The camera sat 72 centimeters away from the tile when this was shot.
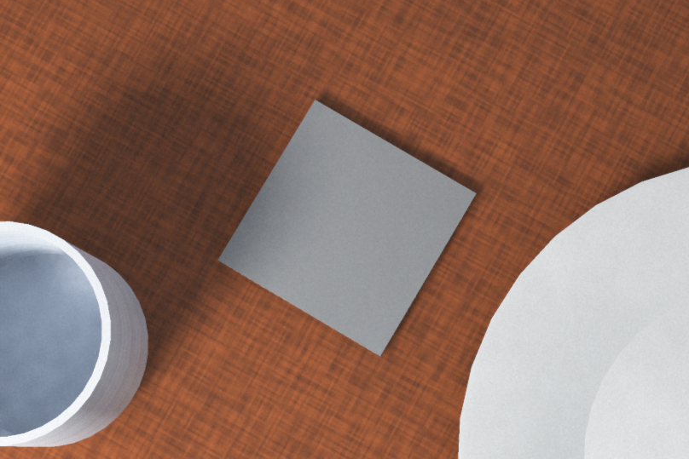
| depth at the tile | 72 centimeters |
